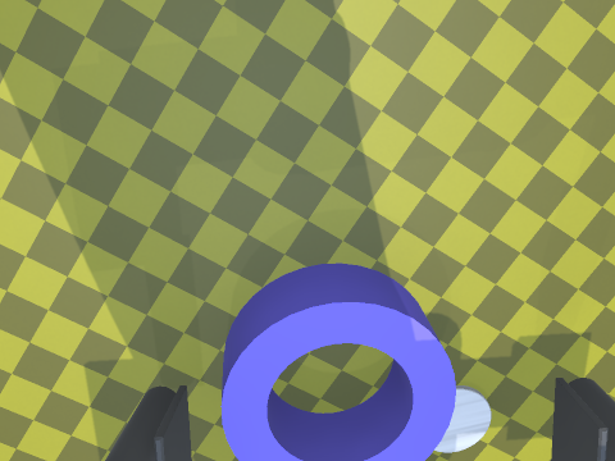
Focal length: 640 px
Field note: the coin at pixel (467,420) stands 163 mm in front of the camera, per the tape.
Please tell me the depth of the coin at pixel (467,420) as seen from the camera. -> It's 163 mm away.
